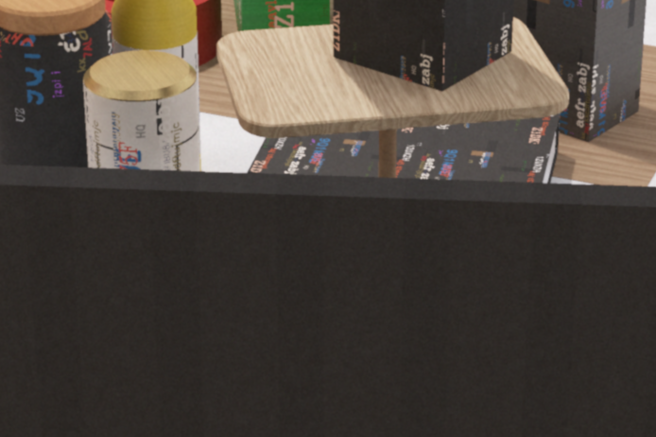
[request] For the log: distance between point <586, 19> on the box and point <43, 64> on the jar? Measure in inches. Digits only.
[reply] 14.3
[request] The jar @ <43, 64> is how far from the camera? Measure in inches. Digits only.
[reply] 49.1
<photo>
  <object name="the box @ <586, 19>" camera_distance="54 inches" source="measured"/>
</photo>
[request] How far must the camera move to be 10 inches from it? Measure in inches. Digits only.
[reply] 44
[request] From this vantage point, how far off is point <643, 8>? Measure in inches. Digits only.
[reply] 55.6
